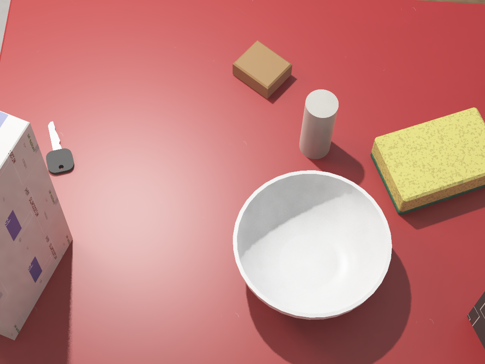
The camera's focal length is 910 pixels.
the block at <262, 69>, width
Just about 4.4 centimetres.

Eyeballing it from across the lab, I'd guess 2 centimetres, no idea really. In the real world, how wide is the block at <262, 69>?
4.4 centimetres wide.

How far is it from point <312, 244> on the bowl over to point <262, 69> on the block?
roughly 16.5 centimetres

